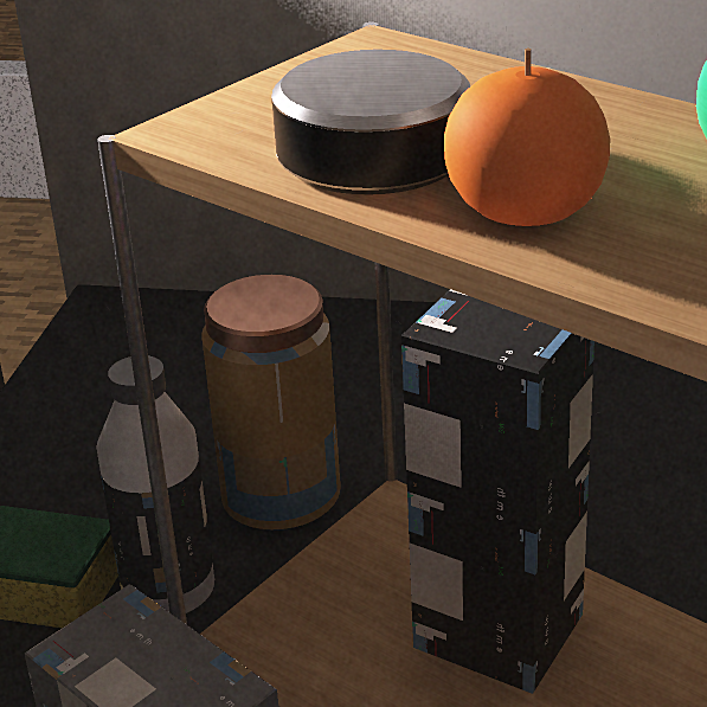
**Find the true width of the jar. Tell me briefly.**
Maybe 75 millimetres.

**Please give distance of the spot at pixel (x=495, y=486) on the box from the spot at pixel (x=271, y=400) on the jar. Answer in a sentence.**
It comes to 195 millimetres.

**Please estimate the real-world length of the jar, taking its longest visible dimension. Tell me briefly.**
Estimated 162 millimetres.

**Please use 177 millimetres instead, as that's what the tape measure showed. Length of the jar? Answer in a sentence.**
The stated value is 177 millimetres.

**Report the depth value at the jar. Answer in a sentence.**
It's 891 millimetres away.

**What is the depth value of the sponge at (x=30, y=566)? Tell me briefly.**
857 millimetres from the camera.

